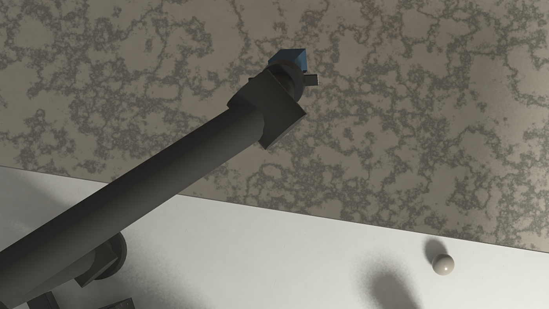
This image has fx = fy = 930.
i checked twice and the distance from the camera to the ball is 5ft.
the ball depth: 5ft
